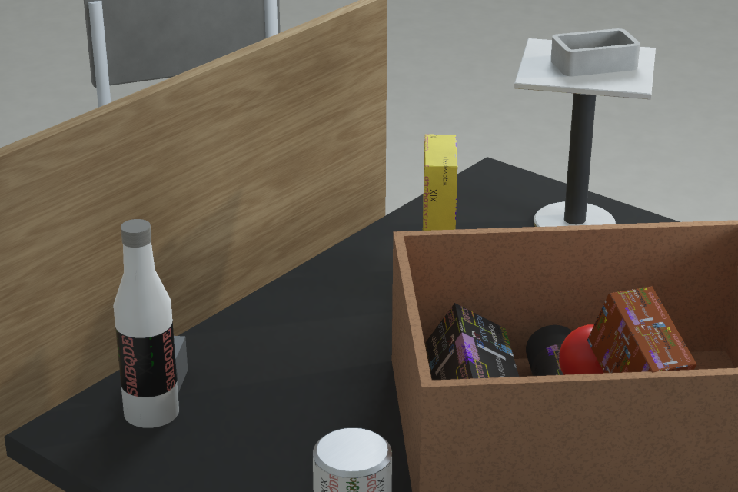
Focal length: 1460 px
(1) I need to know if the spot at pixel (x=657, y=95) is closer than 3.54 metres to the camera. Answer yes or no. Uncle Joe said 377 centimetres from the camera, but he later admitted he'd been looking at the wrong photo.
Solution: no
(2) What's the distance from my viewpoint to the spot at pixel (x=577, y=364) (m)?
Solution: 1.49 metres
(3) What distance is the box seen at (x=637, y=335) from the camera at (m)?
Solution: 1.4 metres
